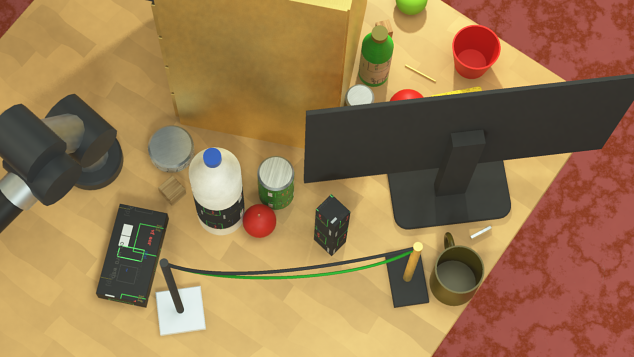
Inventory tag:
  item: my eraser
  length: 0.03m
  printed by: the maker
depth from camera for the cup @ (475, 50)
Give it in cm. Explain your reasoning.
True size ≈ 9.9 cm
Endpoints: (455, 68), (491, 31)
Apparent size = √((491 − 455)² + (68 − 31)²) = 52 px
Focal length ≈ 1310 px
Distance from the camera = focal length × true size / apparent size = 1310 × 9.9 / 52 = 249.4 cm
